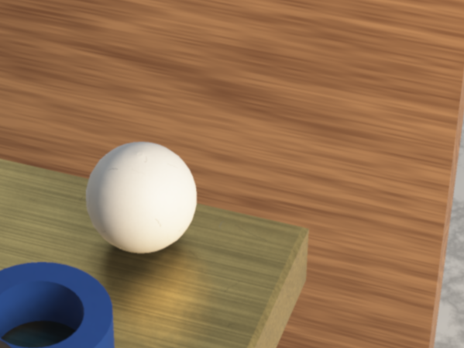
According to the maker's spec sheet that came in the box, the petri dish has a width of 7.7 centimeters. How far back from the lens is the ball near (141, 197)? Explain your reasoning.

Actual size ~ 3.9 cm
Opposite edges: (86, 197), (196, 197)
Size in the image = 196 - 86 = 110 px
Focal length ~ 1680 px
Distance = focal length * actual size / size in the image = 1680 * 3.9 / 110 = 59.6 cm
